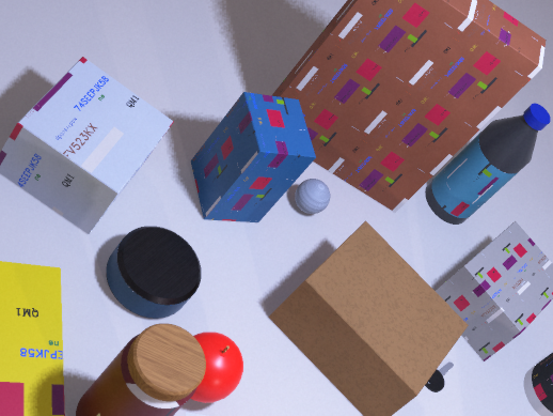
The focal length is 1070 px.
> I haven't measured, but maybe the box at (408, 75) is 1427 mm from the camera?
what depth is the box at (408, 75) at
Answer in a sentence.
The distance from the camera to the box at (408, 75) is 1163 mm.
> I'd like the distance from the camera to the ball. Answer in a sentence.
The z-distance from the camera to the ball is 1181 mm.
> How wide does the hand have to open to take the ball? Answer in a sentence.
The true width of the ball is 38 mm.
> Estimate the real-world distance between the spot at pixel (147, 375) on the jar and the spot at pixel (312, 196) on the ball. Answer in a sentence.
The Euclidean distance from the spot at pixel (147, 375) on the jar to the spot at pixel (312, 196) on the ball measures 381 mm.
